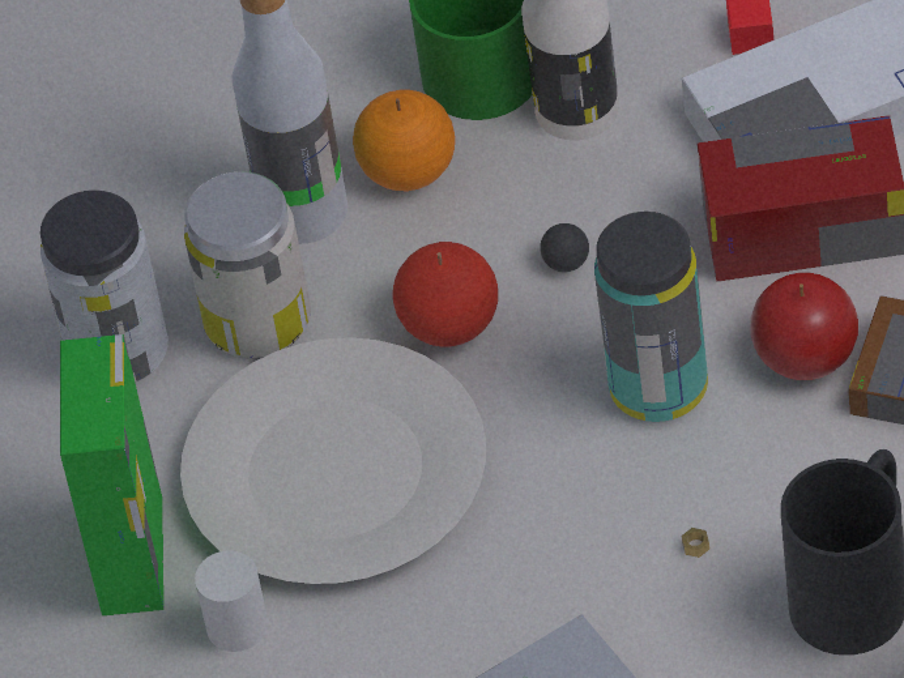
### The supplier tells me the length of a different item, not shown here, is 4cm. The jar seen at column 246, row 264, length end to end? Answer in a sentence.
The true length of the jar seen at column 246, row 264, not its pixel size, is 13cm.

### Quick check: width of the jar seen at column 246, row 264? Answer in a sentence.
The width of the jar seen at column 246, row 264 is 7cm.

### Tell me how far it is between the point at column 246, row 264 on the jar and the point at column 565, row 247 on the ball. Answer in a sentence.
Measured in 3D, the distance from the point at column 246, row 264 on the jar to the point at column 565, row 247 on the ball is 22cm.

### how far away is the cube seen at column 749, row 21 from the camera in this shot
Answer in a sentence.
The camera depth at the cube seen at column 749, row 21 is 361cm.

